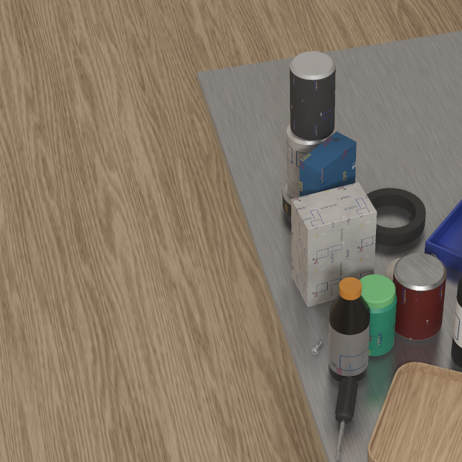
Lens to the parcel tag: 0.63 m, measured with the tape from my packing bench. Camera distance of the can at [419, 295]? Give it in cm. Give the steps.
Actual size ~ 6.7 cm
Opposite edges: (396, 295), (443, 298)
Apparent size = sqrt((443 - 396)**2 + (298 - 295)**2) = 47 px
Focal length ~ 1490 px
Distance from the camera = focal length * actual size / apparent size = 1490 * 6.7 / 47 = 212.4 cm
